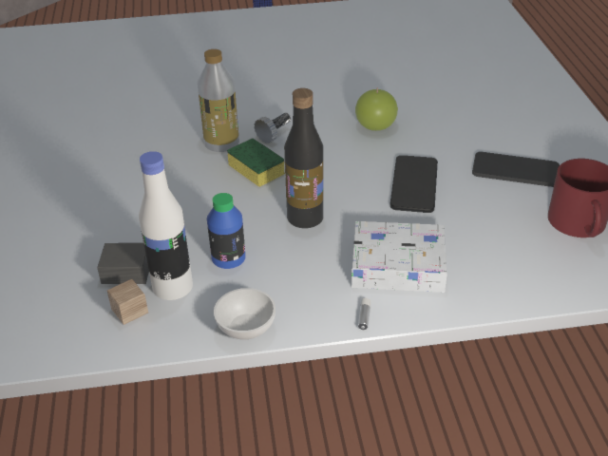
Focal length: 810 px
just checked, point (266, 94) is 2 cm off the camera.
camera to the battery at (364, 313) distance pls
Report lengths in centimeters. 112.8 cm.
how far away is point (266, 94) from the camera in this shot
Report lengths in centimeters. That 2 cm doesn't fit this picture. I'd estimate 162.3 cm.
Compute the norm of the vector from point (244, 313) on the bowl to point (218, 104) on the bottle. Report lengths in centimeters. 42.9 cm.
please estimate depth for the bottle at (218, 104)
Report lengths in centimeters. 140.4 cm.
